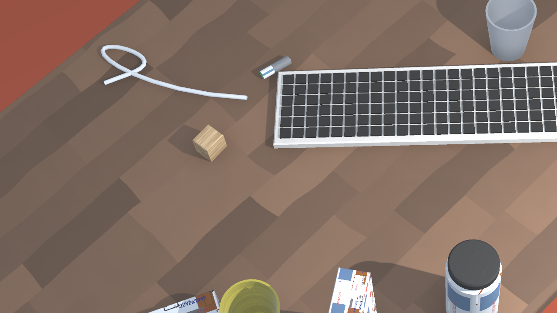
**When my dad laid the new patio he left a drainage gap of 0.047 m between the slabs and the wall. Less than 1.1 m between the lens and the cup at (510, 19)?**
no

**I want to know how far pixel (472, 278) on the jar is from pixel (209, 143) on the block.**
0.5 m

